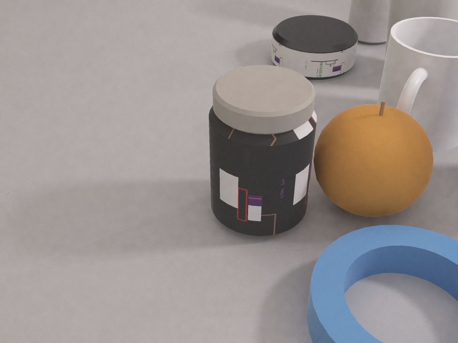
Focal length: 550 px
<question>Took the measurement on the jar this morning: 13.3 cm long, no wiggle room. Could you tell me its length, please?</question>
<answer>13.3 cm</answer>
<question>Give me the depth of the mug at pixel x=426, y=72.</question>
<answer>roughly 48.8 cm</answer>
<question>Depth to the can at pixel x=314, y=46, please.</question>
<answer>roughly 63.1 cm</answer>
